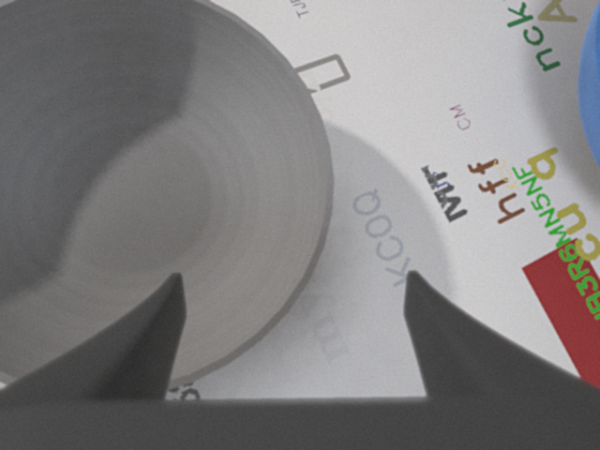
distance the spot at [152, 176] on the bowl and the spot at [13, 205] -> I get 5.7 cm.
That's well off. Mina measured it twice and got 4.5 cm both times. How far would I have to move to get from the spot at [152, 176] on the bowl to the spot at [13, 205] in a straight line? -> I'll go with the given 4.5 cm.
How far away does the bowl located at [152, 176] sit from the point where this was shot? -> It's 17.5 cm away.
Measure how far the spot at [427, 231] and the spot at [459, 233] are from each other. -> I get 1.4 cm.
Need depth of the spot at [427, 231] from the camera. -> Depth: 19.5 cm.
